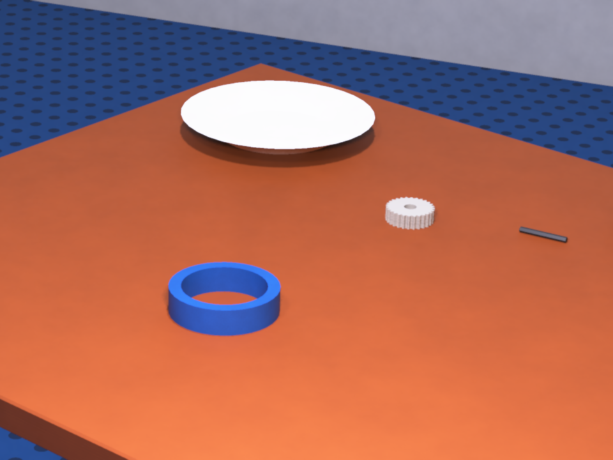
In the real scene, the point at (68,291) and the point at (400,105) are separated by 2 feet, point to point.
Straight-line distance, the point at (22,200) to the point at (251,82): 1.2 feet.
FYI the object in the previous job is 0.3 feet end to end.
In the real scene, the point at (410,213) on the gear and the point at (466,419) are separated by 1.2 feet, point to point.
